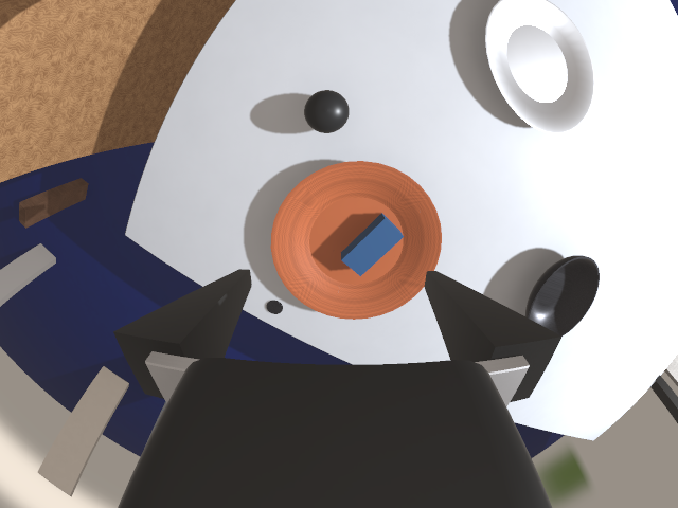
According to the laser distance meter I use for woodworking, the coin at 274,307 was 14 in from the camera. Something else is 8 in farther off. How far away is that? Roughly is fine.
22 in
